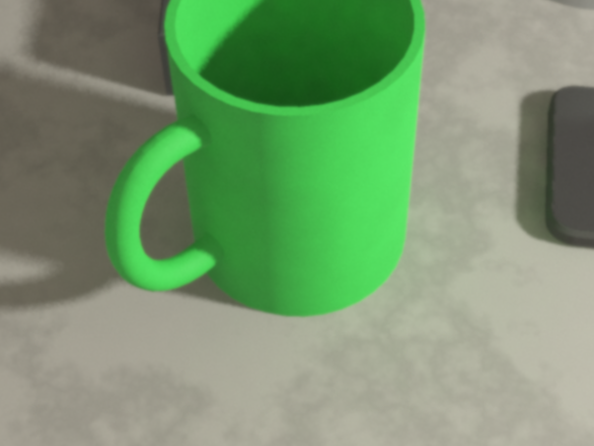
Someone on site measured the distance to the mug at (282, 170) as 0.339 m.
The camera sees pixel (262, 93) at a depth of 0.414 m.
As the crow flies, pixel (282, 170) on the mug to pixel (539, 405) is 0.115 m.
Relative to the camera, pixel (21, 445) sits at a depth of 0.372 m.
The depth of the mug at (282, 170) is 0.339 m.
